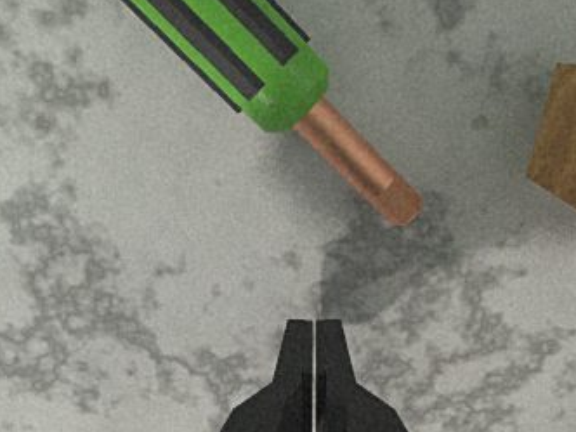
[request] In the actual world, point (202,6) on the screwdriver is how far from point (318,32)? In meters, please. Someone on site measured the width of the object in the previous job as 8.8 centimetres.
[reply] 0.031 m.
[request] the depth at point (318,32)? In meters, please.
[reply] 0.108 m.
